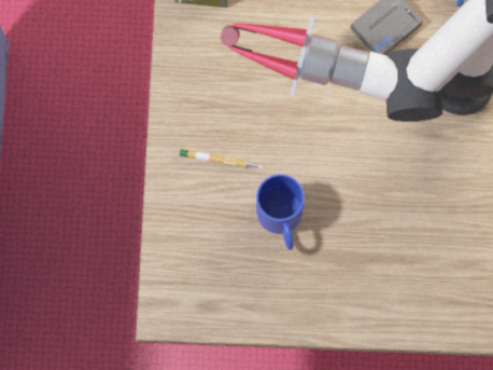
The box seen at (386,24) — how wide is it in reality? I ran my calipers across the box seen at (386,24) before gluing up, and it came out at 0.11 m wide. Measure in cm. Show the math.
Actual size ≈ 11.0 cm (from the question)
Answer: 11.0 cm
